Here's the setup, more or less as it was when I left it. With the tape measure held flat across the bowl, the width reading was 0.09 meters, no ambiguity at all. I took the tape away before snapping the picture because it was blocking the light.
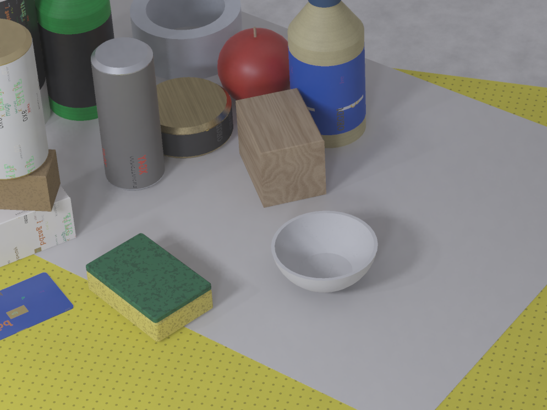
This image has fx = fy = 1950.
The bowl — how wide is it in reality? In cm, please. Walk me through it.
Real size ≈ 9.0 cm (given)
No estimate is needed, so the answer is 9.0 cm.
